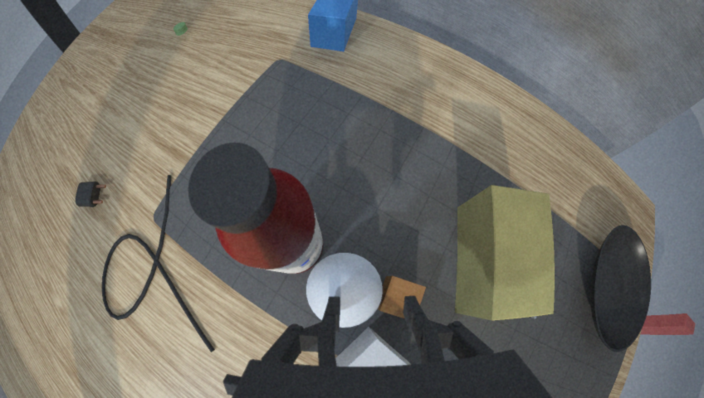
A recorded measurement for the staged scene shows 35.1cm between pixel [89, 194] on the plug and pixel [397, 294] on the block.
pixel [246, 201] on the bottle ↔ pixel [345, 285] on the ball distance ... 10.9cm.
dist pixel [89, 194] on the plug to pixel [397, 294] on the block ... 35.1cm.
